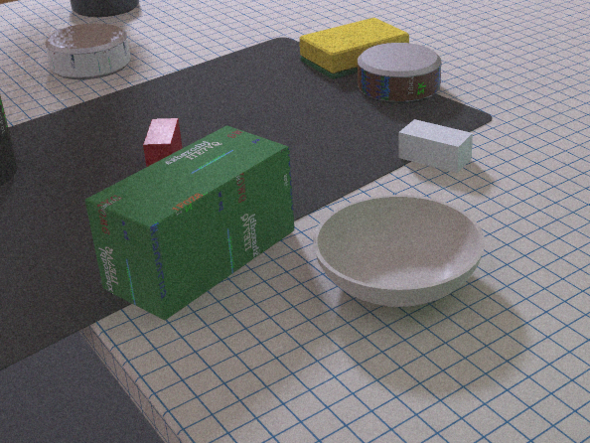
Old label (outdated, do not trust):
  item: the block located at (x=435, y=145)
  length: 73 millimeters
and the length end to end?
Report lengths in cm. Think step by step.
Depth ~ 76.9 cm
Opposite edges: (399, 137), (470, 154)
Size in the image = sqrt((470 - 399)**2 + (154 - 137)**2) = 73 px
Focal length ~ 890 px
Actual size = depth * size in the image / focal length = 76.9 * 73 / 890 = 6.3 cm
